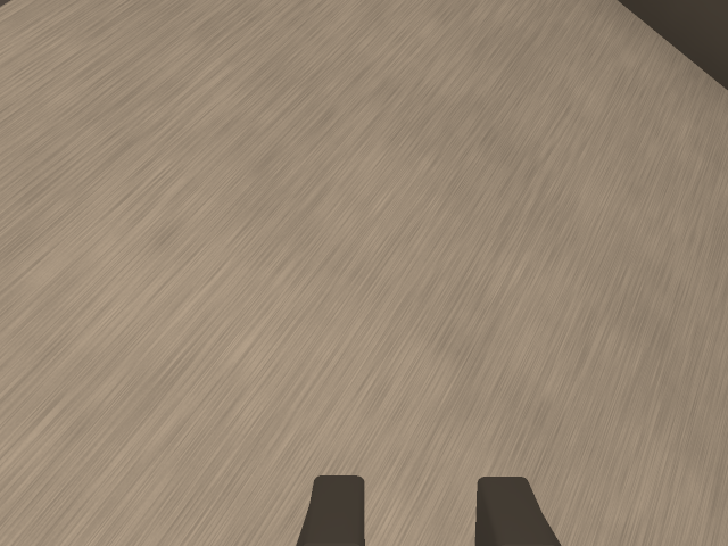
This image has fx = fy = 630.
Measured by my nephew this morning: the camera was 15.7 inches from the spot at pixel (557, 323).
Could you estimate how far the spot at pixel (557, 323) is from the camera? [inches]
15.7 inches.
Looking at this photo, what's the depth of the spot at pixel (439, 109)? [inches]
17.1 inches.
